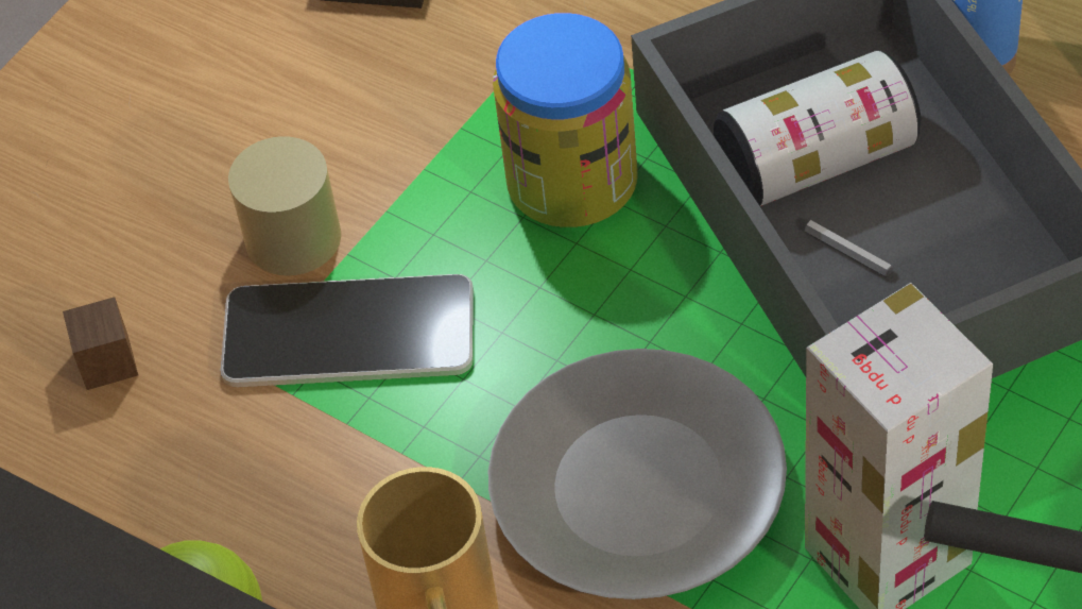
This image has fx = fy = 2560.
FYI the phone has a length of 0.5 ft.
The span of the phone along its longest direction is 0.5 ft.
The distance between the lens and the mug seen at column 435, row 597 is 4.4 ft.
